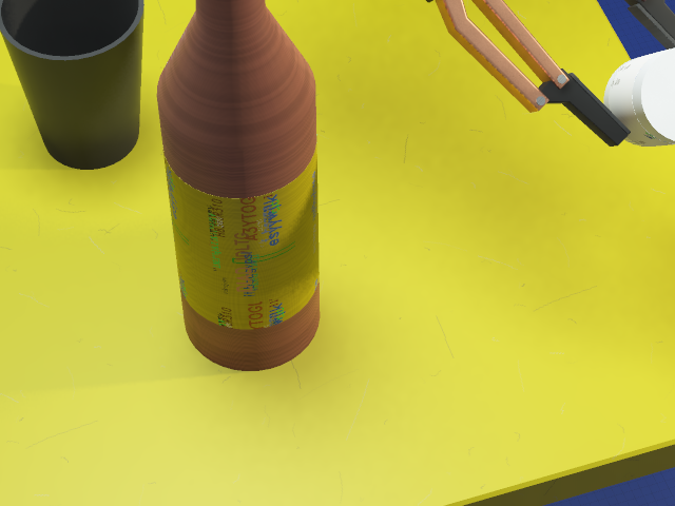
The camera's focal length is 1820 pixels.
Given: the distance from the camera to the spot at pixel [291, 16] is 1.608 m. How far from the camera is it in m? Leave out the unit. 1.608
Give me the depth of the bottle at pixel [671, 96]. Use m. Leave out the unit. 1.201
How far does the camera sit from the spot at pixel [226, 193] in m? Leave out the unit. 1.211
